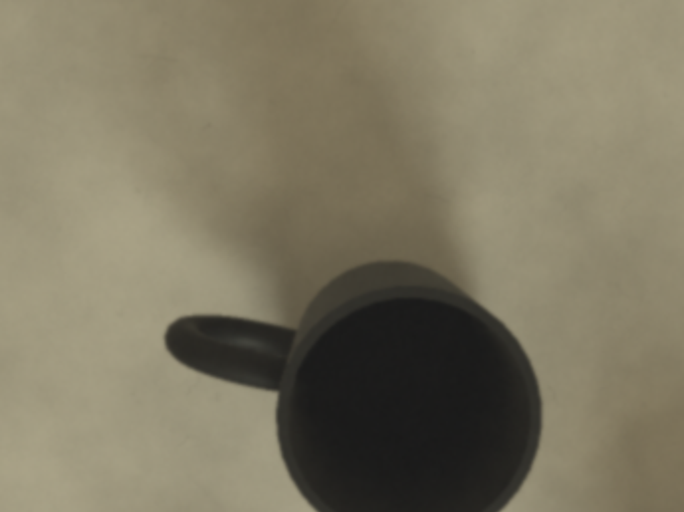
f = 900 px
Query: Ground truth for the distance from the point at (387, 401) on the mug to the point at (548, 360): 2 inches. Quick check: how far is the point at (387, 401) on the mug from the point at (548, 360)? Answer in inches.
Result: It comes to 2 inches.
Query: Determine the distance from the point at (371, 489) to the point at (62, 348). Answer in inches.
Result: Straight line: 4 inches.
